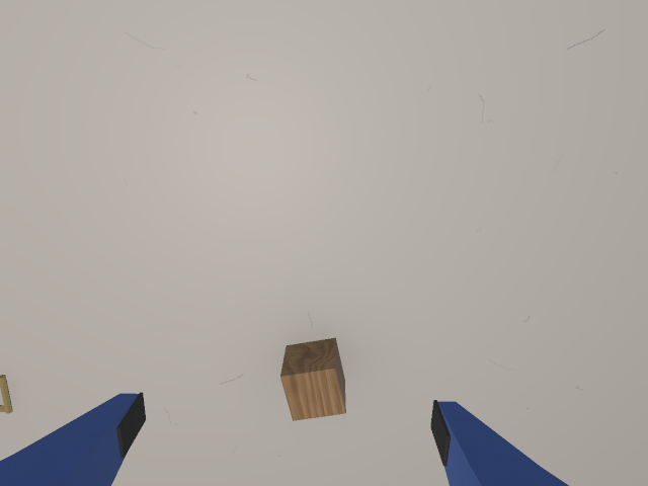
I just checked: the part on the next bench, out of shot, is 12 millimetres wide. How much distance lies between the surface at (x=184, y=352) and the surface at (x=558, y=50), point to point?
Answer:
207 millimetres
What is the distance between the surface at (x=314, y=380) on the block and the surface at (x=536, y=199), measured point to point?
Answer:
121 millimetres
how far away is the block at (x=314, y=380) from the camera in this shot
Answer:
186 millimetres
